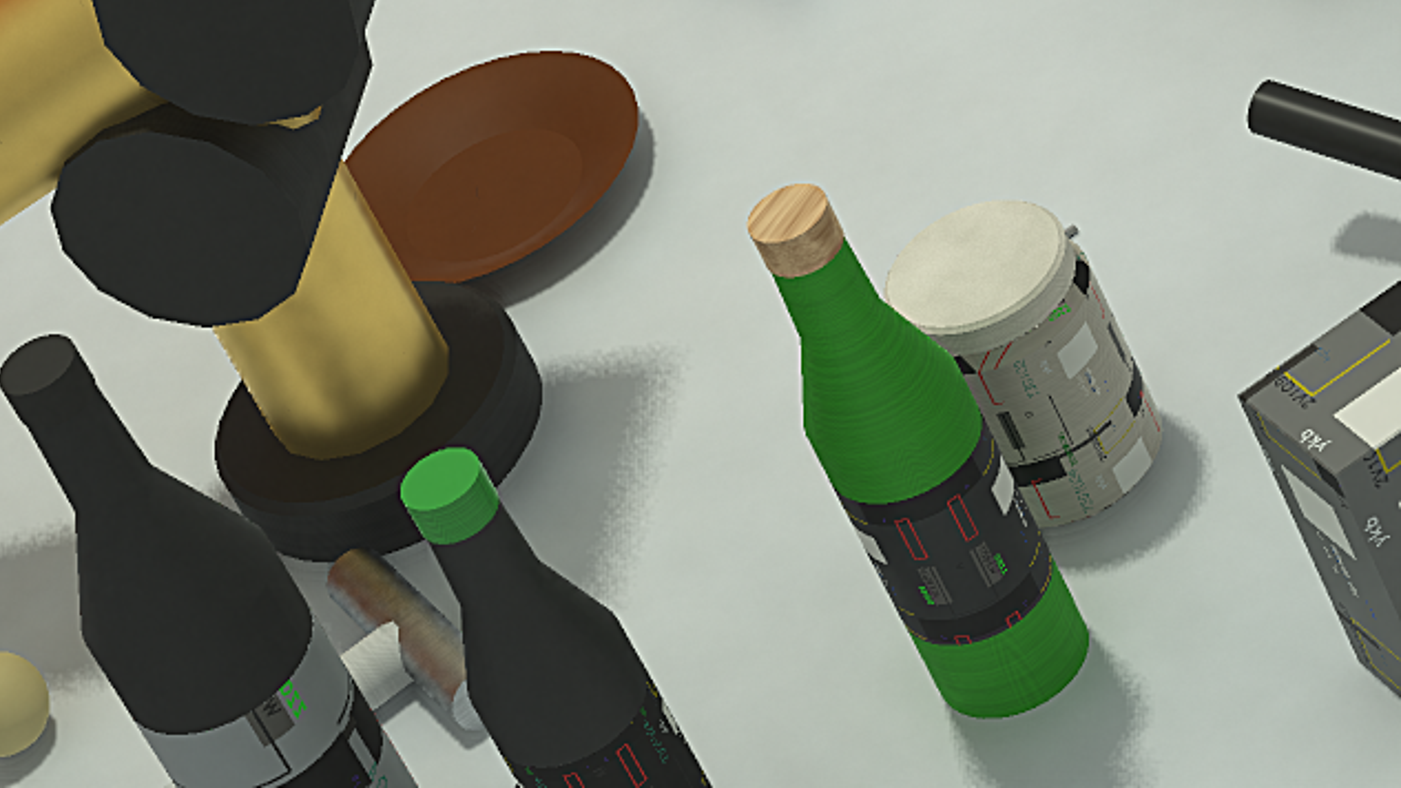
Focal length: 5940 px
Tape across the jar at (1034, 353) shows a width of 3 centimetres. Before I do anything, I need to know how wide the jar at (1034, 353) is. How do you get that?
Real size = 3.0 cm (from the question)
There's nothing to calculate: the width is 3.0 cm.
